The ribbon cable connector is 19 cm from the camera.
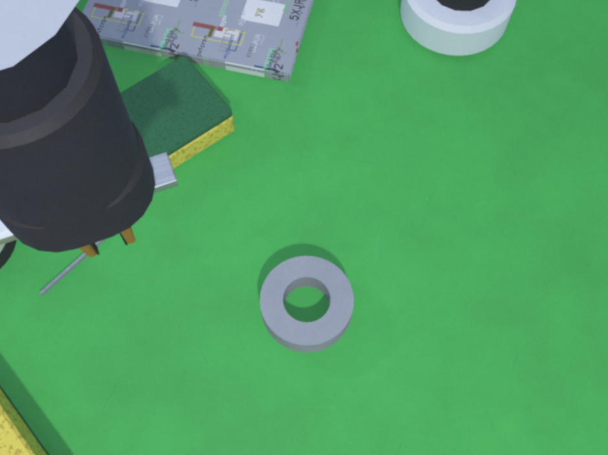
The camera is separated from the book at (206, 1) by 58.9 cm.
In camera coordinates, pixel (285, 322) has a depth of 46.4 cm.
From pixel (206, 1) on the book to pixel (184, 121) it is 13.2 cm.
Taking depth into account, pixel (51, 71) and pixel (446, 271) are 34 cm apart.
